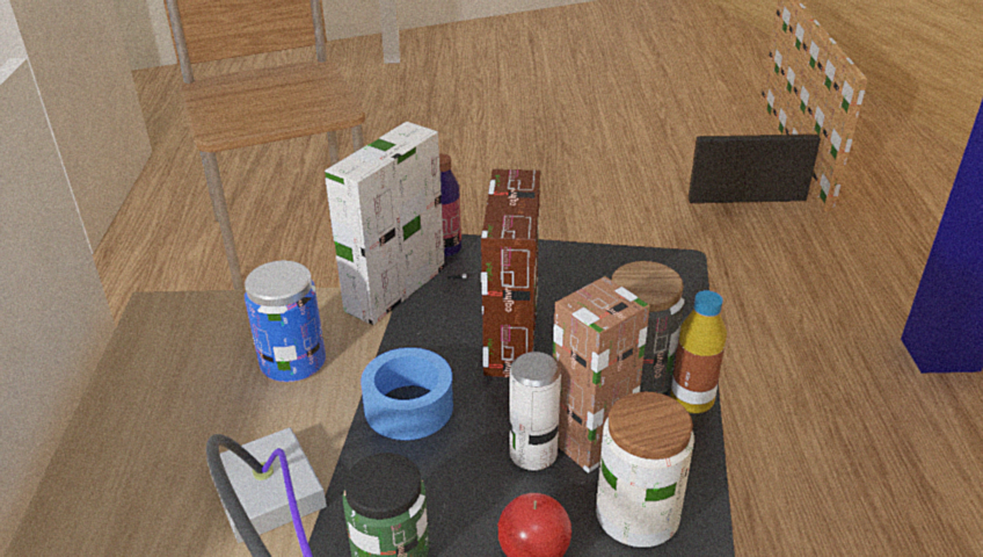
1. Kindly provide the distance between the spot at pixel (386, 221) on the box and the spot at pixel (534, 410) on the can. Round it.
Somewhere around 14 inches.
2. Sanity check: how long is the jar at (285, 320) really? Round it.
Estimated 6 inches.
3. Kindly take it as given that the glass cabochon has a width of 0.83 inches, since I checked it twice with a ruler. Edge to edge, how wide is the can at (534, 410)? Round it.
Around 2 inches, I'd say.
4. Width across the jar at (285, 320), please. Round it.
Approximately 3 inches.
